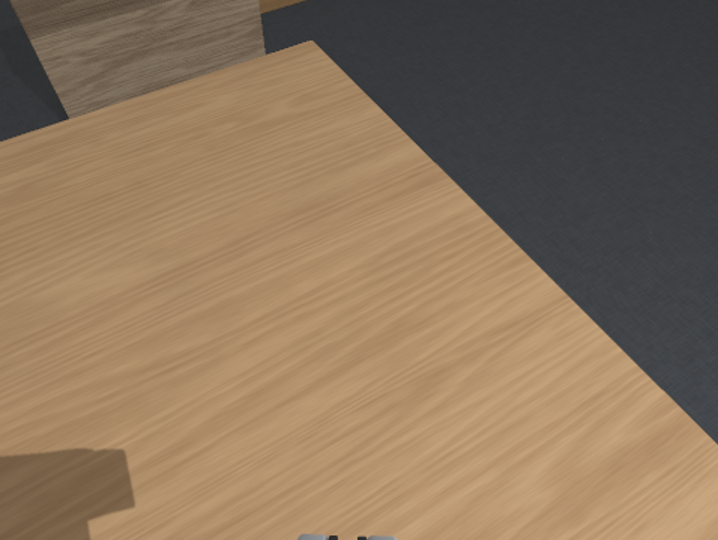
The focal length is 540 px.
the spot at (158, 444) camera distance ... 277 mm
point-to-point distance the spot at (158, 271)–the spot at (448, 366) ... 193 mm
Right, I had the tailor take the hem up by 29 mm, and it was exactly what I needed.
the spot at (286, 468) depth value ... 271 mm
